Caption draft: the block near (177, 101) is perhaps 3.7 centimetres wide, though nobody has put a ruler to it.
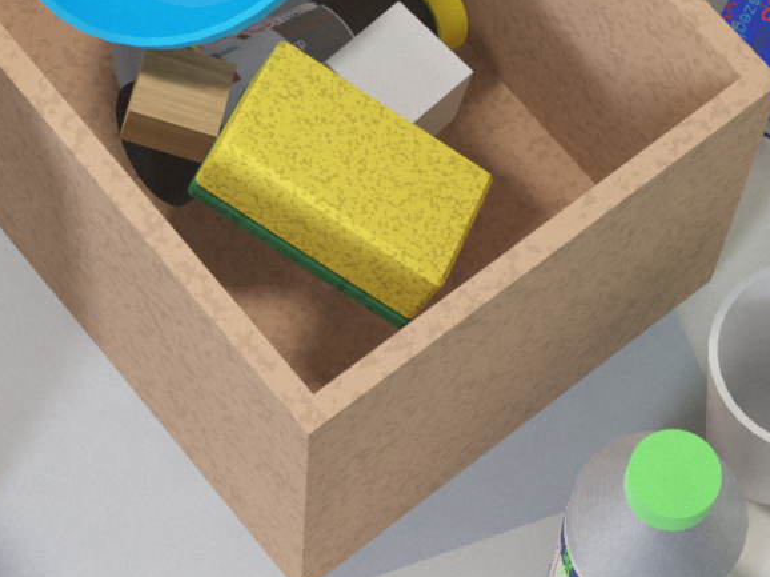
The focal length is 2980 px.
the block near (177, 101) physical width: 3.2 centimetres
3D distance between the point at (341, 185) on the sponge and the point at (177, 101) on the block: 7.1 centimetres
